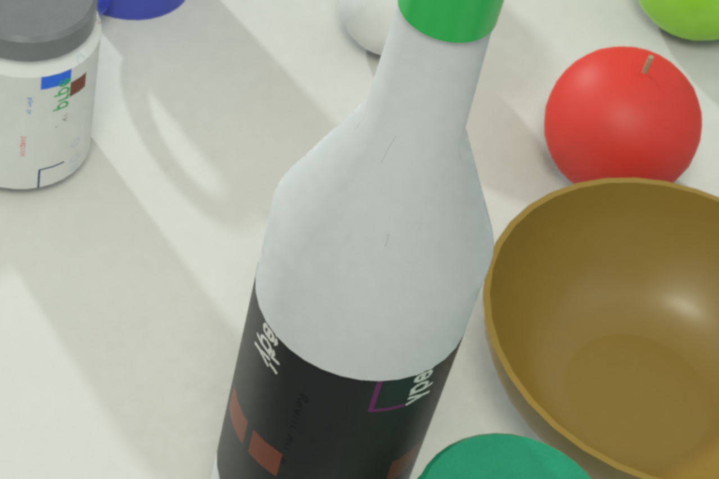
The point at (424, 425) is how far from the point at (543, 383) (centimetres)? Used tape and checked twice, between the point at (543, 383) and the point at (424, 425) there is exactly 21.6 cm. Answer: 21.6 cm
